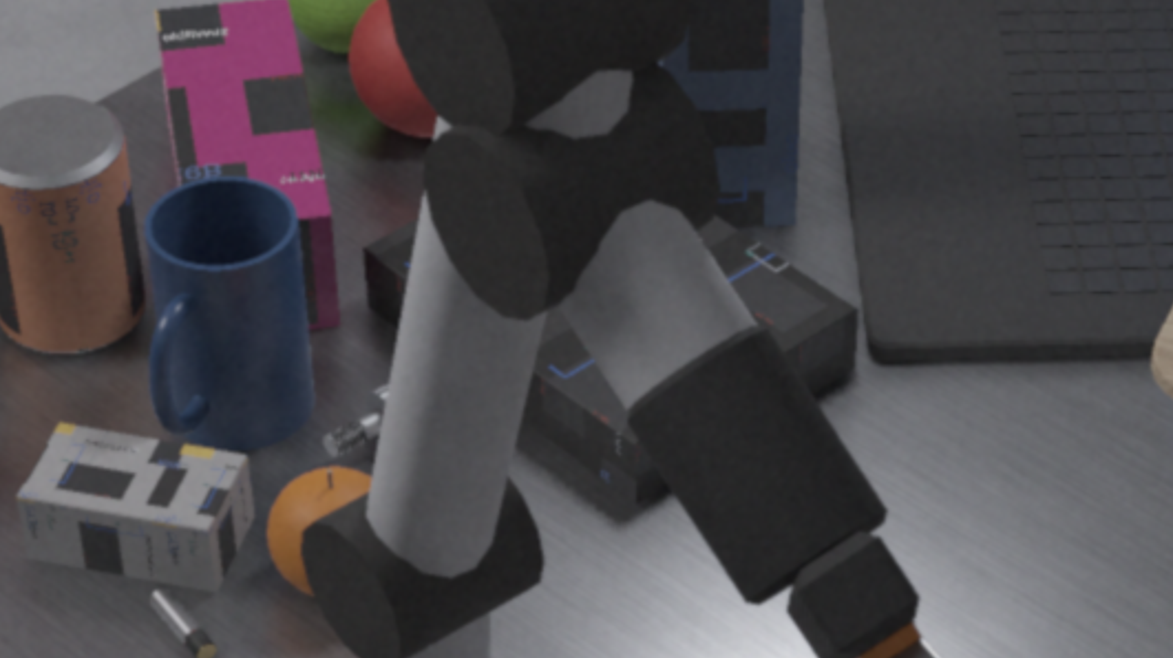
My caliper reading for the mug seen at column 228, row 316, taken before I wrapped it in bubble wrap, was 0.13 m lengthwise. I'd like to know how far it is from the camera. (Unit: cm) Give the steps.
True size ≈ 13.0 cm (your figure)
Edges: (225, 177), (232, 448)
Size in the image = √((232 − 225)² + (448 − 177)²) = 271 px
Focal length ≈ 3360 px
Distance from the camera = focal length × true size ÷ size in the image = 3360 × 13.0 ÷ 271 = 161.2 cm
